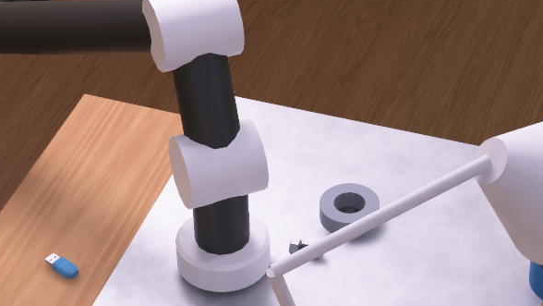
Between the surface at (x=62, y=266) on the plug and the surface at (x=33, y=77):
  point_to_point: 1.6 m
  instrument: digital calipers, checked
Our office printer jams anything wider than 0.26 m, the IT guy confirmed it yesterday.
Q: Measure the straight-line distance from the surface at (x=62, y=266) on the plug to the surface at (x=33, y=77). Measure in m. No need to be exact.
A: 1.6 m
